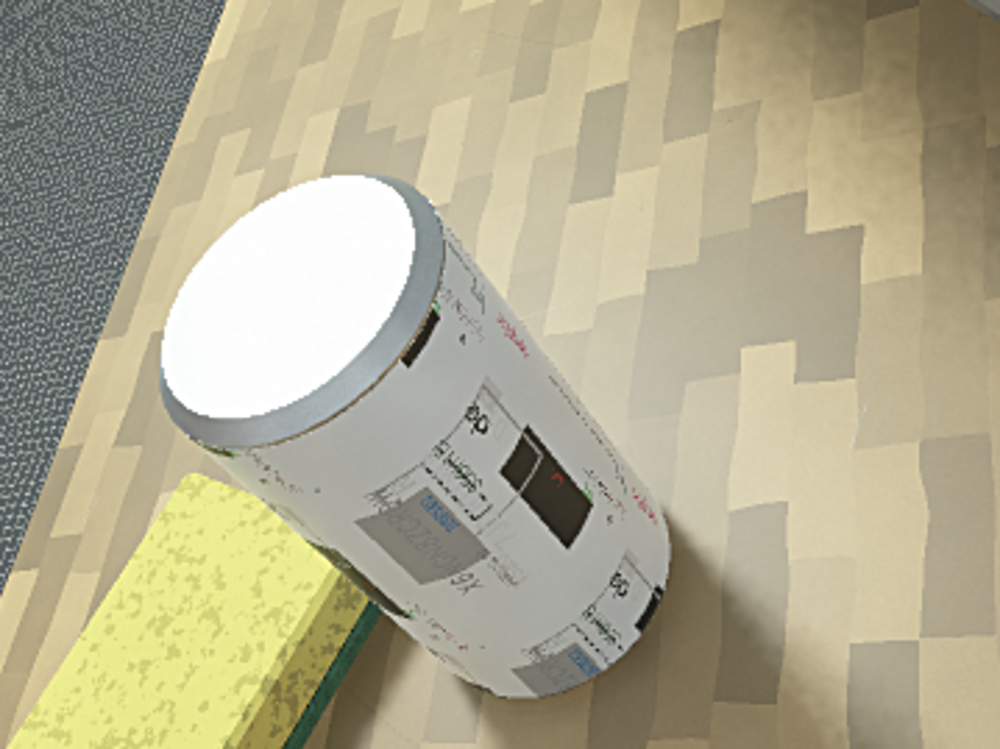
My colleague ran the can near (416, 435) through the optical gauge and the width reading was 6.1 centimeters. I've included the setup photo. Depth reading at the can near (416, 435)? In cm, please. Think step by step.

Real span ≈ 6.1 cm, as given
Edges: (318, 550), (531, 337)
Span in the image = √((531 - 318)² + (550 - 337)²) = 301 px
Focal length ≈ 1400 px
Distance from the camera = focal length × real span / span in the image = 1400 × 6.1 / 301 = 28.4 cm
